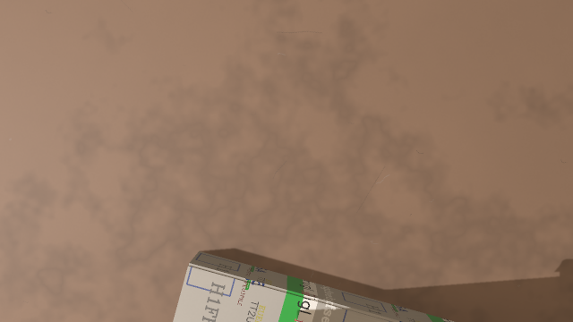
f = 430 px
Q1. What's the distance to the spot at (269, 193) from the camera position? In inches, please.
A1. About 7.7 inches.

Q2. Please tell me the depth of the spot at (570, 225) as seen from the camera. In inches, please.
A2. About 7.7 inches.

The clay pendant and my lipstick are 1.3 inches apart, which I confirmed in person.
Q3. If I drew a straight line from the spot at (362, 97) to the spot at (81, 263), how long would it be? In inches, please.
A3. About 5.8 inches.

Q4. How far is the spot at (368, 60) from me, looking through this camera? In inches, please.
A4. About 7.6 inches.

